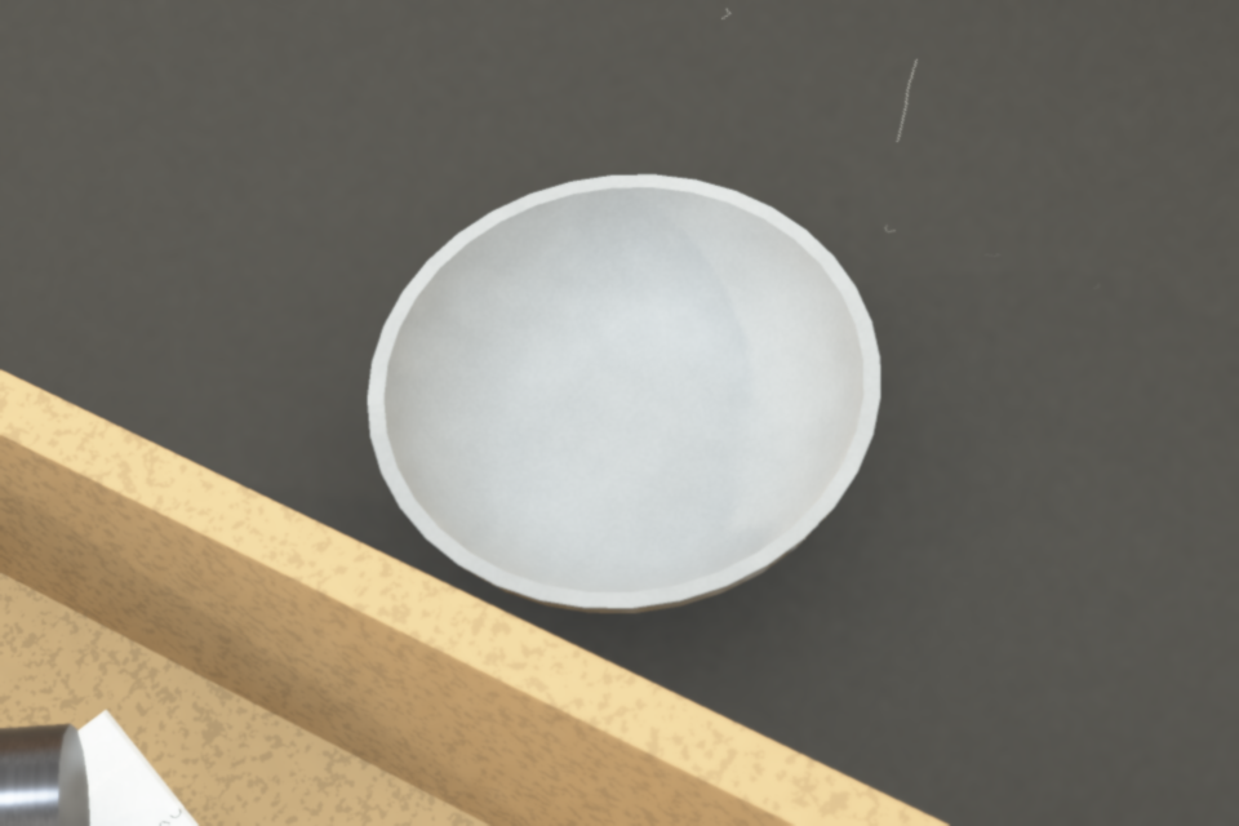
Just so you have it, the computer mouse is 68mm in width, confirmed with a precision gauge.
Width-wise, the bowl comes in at 94mm.
